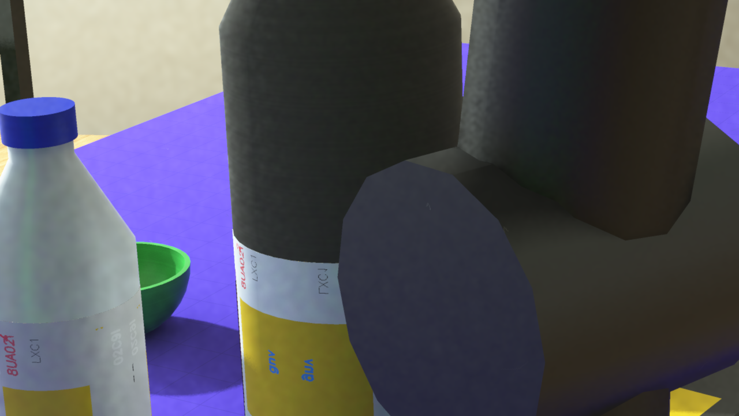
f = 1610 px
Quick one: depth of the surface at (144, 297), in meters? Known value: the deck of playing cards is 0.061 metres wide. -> about 0.881 metres
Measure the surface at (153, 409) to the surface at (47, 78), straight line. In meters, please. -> about 3.075 metres
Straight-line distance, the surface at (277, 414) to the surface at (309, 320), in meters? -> about 0.044 metres
